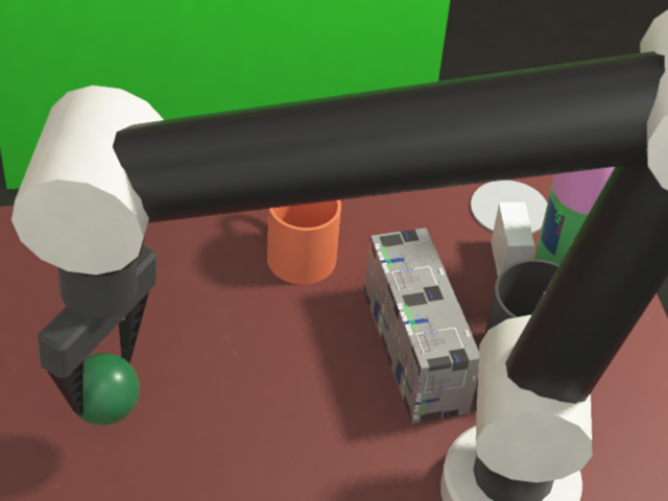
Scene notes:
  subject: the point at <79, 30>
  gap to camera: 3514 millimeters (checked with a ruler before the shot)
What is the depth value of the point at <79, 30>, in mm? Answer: 3514
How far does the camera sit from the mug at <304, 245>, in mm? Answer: 1975
